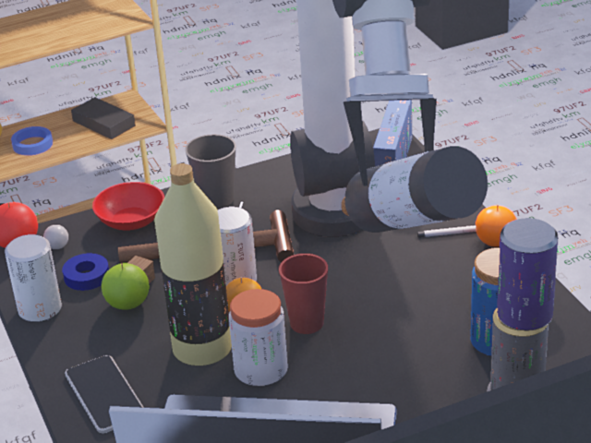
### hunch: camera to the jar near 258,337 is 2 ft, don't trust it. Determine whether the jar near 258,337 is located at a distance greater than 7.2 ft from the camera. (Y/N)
N

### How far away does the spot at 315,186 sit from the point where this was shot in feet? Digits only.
7.2

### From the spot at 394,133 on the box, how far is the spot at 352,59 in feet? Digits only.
0.8

